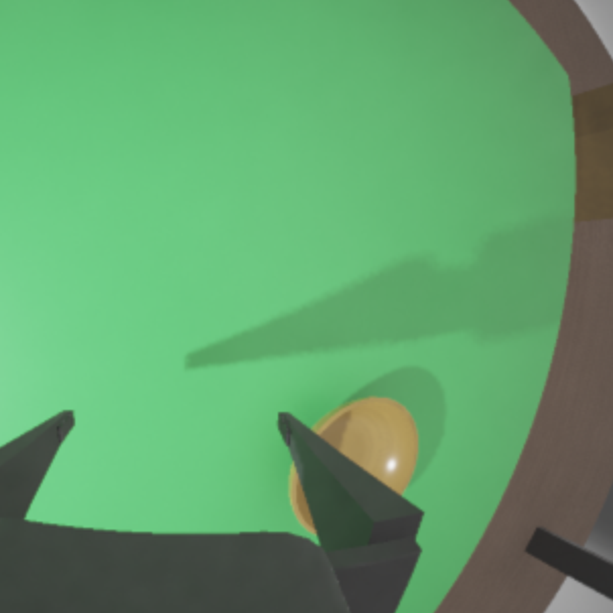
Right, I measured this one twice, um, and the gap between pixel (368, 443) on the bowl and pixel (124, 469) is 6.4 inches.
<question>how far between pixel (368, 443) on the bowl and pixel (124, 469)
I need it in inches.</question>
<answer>6.4 inches.</answer>
